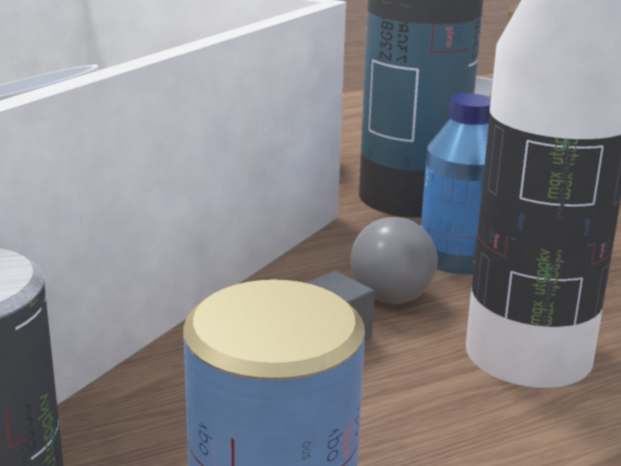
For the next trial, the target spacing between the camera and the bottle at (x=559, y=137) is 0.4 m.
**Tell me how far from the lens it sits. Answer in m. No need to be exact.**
0.48 m

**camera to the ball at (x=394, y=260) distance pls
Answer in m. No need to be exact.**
0.59 m

